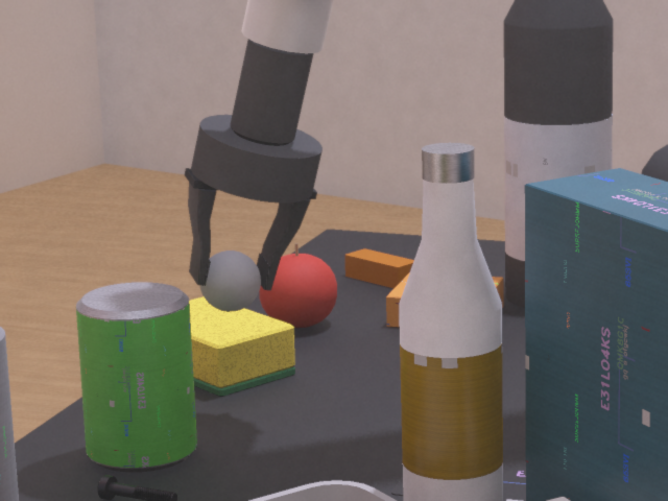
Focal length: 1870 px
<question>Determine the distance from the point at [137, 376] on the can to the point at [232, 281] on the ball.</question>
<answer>About 11.5cm, straight-line.</answer>
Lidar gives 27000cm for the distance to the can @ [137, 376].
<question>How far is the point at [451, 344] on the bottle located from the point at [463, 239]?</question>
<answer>My estimate is 6.1cm.</answer>
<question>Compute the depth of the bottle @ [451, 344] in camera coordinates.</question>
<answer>Close to 106.7cm.</answer>
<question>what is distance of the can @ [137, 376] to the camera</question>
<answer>That 27000cm doesn't fit this picture. I'd estimate 120cm.</answer>
